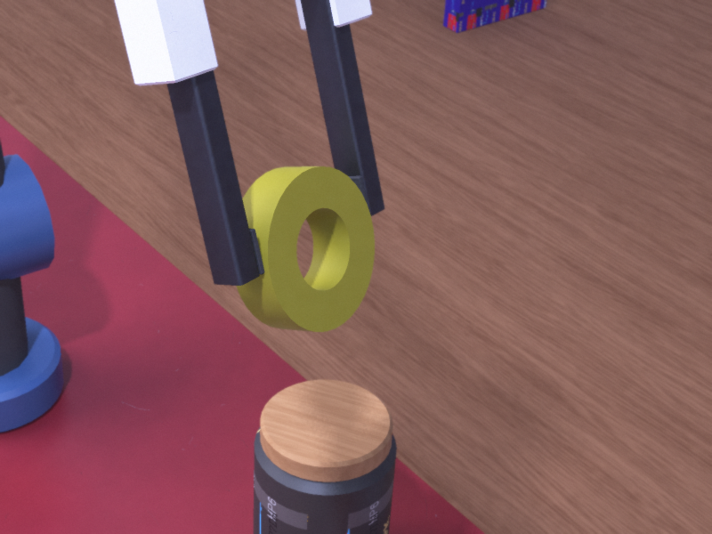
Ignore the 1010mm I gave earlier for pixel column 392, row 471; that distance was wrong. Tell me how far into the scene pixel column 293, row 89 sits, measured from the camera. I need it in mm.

2851mm

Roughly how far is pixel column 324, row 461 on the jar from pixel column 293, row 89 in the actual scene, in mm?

2206mm

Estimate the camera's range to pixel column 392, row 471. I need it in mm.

743mm

